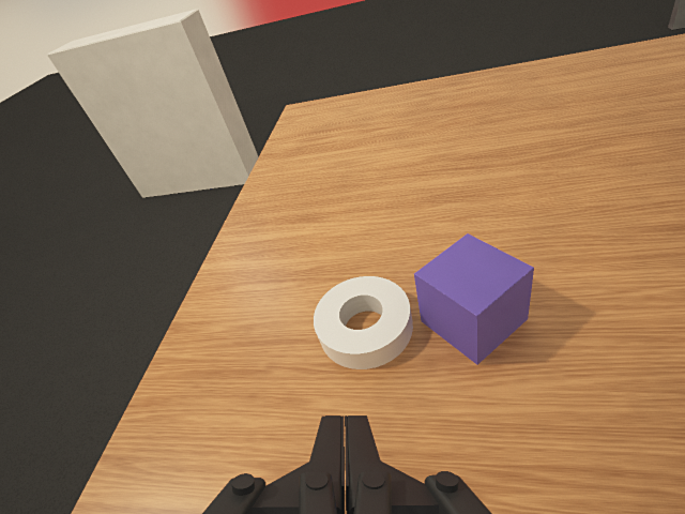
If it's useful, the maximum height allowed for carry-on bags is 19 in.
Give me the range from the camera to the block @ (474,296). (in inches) 9.5
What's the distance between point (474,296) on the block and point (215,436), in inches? 7.5
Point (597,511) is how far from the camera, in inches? 7.7
